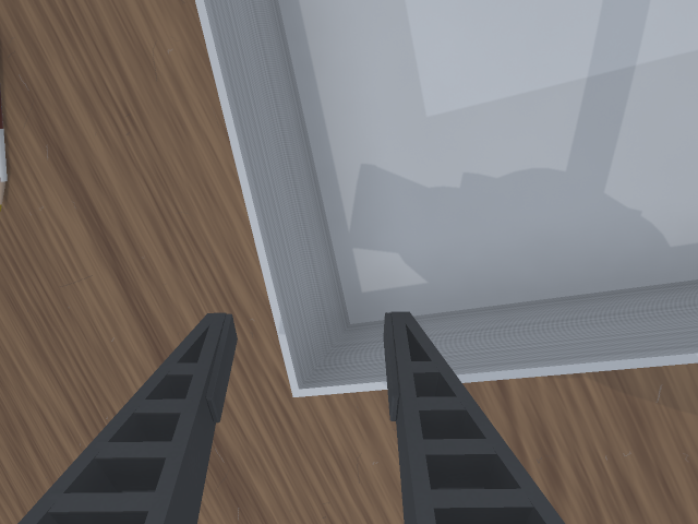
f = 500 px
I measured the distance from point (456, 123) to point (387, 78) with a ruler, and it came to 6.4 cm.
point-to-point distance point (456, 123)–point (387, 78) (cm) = 6.4
